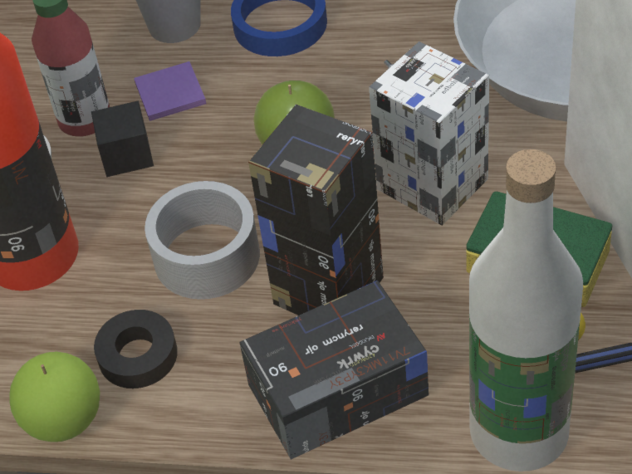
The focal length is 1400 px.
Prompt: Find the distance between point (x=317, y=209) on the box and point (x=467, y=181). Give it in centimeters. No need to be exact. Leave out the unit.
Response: 23

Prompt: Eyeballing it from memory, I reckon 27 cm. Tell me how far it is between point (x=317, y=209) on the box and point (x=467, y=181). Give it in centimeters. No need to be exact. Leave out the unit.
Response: 23

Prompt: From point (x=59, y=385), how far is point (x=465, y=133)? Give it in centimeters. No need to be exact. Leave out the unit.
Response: 40

